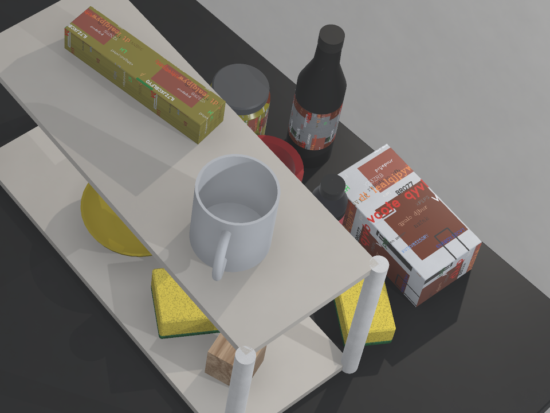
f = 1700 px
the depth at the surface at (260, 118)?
The depth is 210 cm.

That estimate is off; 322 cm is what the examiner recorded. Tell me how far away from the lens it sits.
322 cm from the camera.

